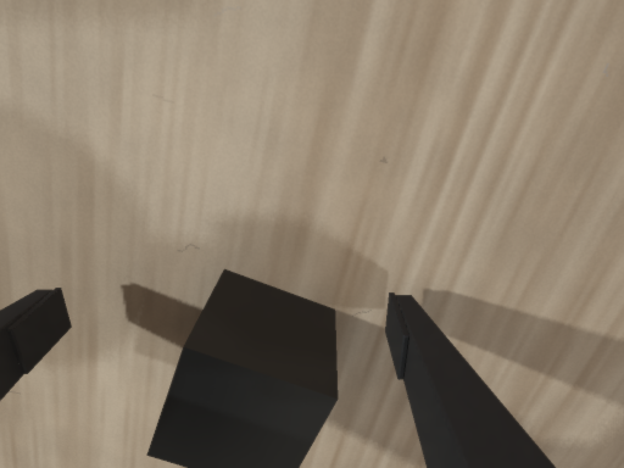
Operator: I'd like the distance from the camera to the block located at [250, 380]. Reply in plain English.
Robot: Close to 9.8 centimeters.
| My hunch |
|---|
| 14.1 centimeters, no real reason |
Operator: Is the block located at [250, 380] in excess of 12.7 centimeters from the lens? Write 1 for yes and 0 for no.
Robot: 0
